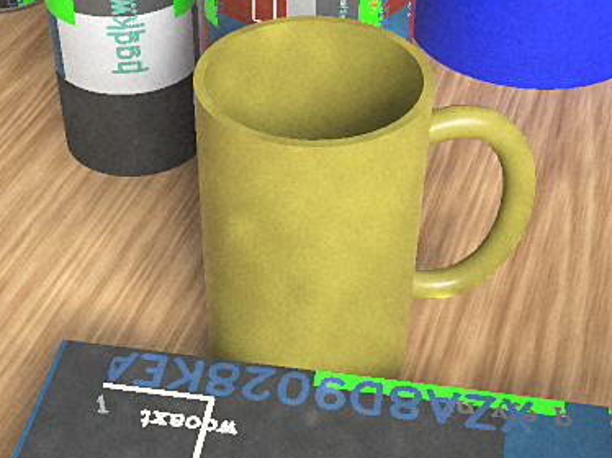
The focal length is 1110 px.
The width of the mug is 10.3 centimetres.
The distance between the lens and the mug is 29.7 centimetres.
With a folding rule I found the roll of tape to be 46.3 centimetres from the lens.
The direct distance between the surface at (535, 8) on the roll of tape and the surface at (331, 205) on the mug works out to 21.6 centimetres.
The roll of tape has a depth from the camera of 46.3 centimetres.
